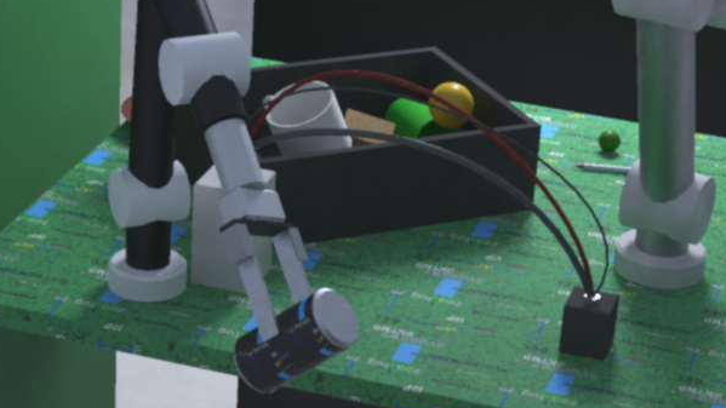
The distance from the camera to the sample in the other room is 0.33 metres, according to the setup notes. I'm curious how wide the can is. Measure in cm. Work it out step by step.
Depth ≈ 219.0 cm
Edge pixels: (280, 313), (312, 369)
Size in pixels = √((312 − 280)² + (369 − 313)²) = 64 px
Focal length ≈ 2180 px
Physical size = depth × size in pixels ÷ focal length = 219.0 × 64 ÷ 2180 = 6.4 cm
